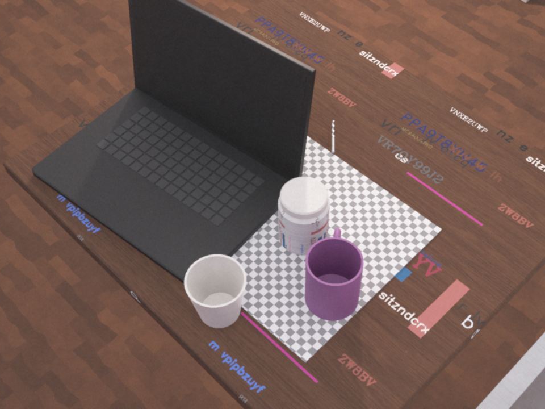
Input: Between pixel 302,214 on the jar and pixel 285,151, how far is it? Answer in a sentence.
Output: It's about 15.2 cm.
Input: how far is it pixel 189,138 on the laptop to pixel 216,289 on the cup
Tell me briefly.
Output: About 29 cm, straight-line.
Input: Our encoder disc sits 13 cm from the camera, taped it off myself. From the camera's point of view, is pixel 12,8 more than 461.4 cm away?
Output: Nope.
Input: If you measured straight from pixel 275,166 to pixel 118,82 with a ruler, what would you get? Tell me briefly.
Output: ~137.8 cm
